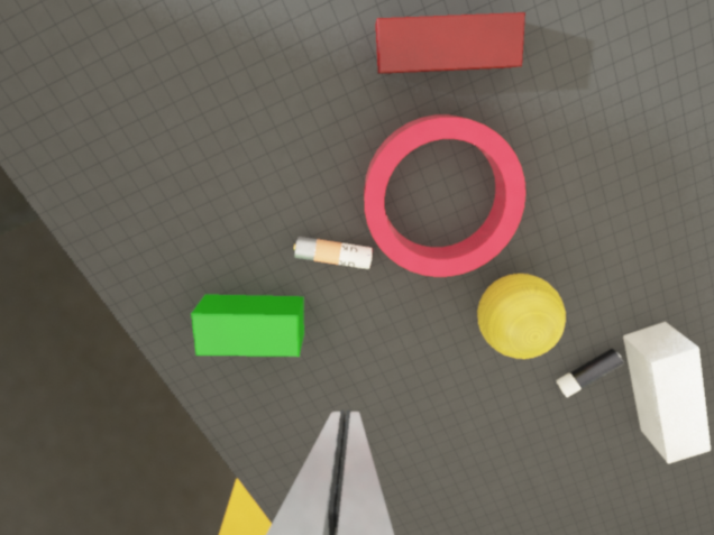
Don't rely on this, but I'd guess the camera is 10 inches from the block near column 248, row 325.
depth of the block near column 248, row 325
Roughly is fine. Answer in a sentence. The z-distance from the camera to the block near column 248, row 325 is 12 inches.
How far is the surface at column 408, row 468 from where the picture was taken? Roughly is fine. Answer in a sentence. The surface at column 408, row 468 has a depth from the camera of 15 inches.
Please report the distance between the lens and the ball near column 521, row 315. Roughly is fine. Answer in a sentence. The camera depth at the ball near column 521, row 315 is 11 inches.
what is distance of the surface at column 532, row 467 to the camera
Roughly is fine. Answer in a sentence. The surface at column 532, row 467 has a depth from the camera of 15 inches.
